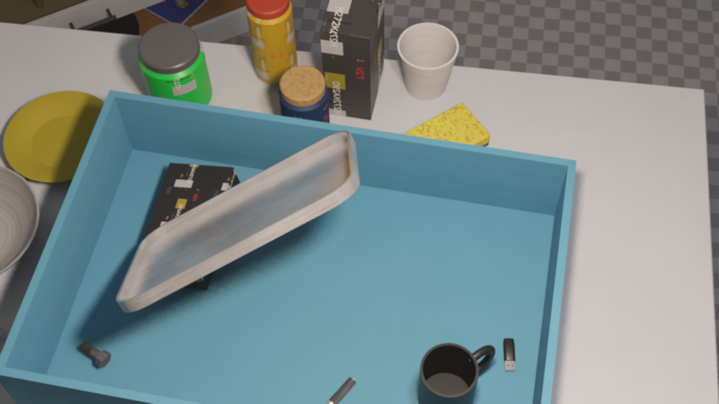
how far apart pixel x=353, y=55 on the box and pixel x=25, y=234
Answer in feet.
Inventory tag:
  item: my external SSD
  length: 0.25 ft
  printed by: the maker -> ~1.6 ft
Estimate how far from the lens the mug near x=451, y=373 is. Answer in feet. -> ~4.1 ft
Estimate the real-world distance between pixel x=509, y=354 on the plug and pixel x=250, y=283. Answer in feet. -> ~1.1 ft
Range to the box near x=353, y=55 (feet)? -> ~4.5 ft
